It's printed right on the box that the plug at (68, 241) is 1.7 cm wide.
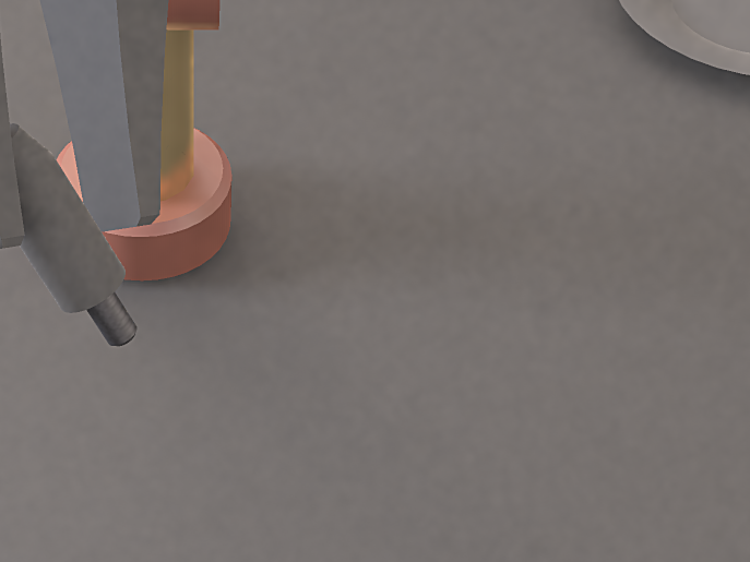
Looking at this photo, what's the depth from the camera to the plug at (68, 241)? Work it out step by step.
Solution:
Actual size: about 1.7 cm (from the question)
Opposite edges: (28, 258), (92, 218)
Size in the image = sqrt((92 - 28)^2 + (258 - 218)^2) = 75 px
Focal length: about 1770 px
Depth = focal length * actual size / size in the image = 1770 * 1.7 / 75 = 40.1 cm
